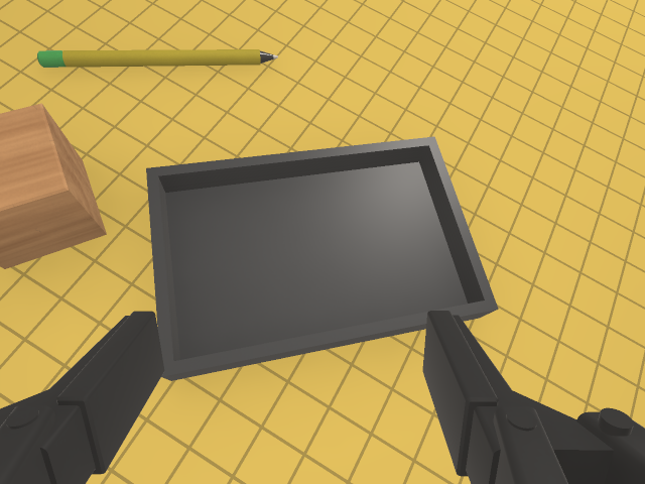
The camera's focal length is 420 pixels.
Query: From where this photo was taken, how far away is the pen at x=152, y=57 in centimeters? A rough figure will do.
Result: 23 centimetres
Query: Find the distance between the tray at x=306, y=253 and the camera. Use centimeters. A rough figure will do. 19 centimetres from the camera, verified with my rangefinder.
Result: 19 centimetres
